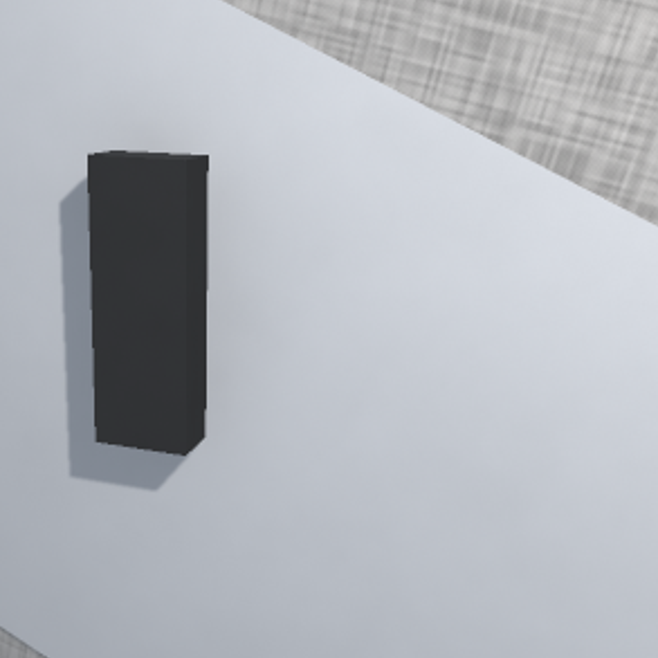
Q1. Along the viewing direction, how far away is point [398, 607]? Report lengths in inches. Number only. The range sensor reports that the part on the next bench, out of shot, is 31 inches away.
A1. 13.1

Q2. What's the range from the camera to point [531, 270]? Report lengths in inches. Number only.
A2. 11.5

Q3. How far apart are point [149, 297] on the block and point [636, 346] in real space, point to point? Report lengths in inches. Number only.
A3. 6

